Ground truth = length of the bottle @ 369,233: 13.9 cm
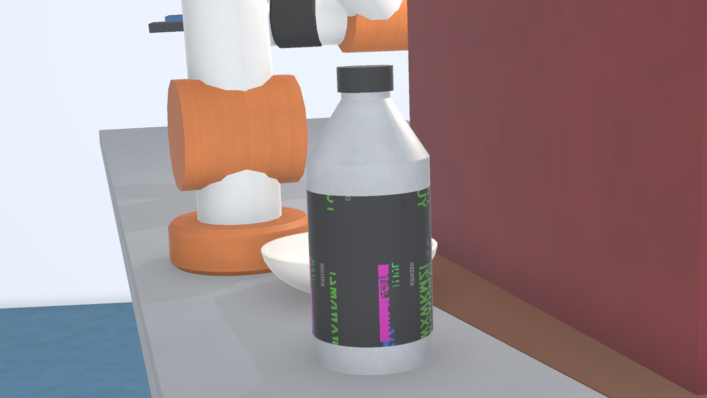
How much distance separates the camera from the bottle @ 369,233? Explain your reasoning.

Real size = 13.9 cm (from the question)
Opposite edges: (364, 65), (374, 374)
Size in pixels = sqrt((374 - 364)^2 + (374 - 65)^2) = 309 px
Focal length: about 1020 px
Distance = focal length * real size / size in pixels = 1020 * 13.9 / 309 = 45.9 cm
